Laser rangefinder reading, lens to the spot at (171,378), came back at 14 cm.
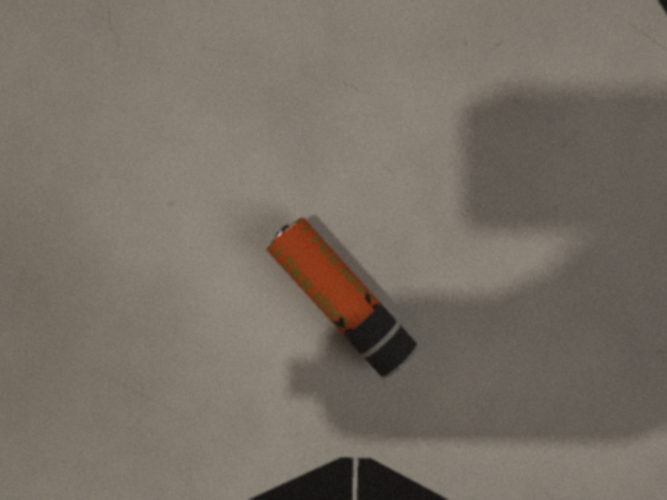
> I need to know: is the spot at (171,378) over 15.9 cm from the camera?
No
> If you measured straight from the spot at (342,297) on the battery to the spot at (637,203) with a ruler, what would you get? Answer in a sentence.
Measured point to point, the spot at (342,297) on the battery and the spot at (637,203) are 8.1 cm apart.
